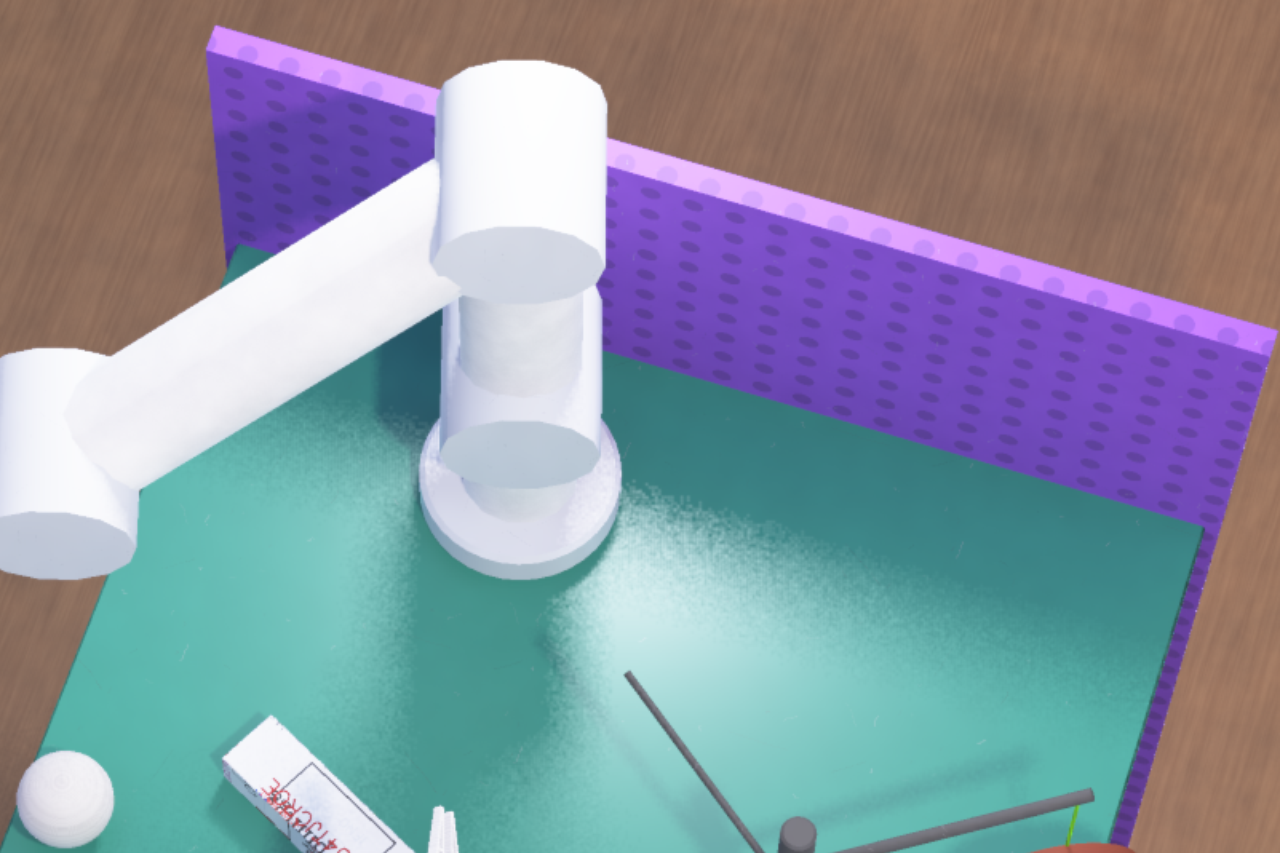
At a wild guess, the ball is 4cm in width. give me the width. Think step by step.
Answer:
Depth ~ 374.3 cm
Opposite edges: (18, 799), (112, 799)
Span in the image = 112 - 18 = 94 px
Focal length ~ 5490 px
Real span = depth * span in the image / focal length = 374.3 * 94 / 5490 = 6.4 cm
